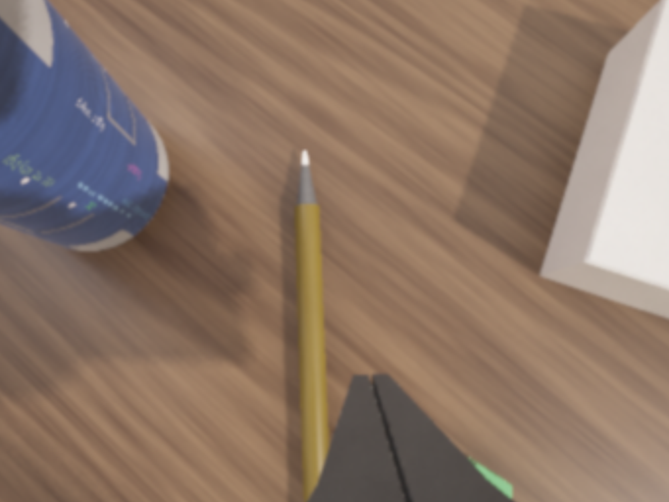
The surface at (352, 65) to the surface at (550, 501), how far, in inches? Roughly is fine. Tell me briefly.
6 in
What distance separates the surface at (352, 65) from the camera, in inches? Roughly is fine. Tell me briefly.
I'd estimate 7 in.
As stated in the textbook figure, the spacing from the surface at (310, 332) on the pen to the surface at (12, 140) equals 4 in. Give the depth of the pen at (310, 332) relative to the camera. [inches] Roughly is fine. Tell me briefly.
Depth: 7 in.
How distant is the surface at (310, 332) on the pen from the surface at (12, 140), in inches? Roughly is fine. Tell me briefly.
According to the information above, 4 in.
